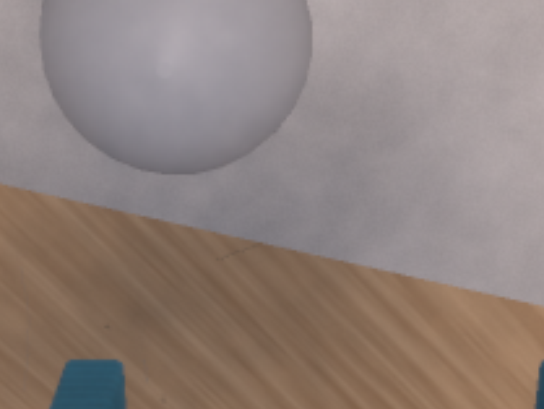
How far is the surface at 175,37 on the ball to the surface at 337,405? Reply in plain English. 16 centimetres or so.
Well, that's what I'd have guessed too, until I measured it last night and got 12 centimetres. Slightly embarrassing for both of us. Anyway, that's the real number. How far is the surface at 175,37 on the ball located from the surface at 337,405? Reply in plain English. I'll go with the given 12 centimetres.
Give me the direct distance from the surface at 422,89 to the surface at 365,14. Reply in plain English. It comes to 2 centimetres.
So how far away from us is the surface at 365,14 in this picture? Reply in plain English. It's 21 centimetres away.
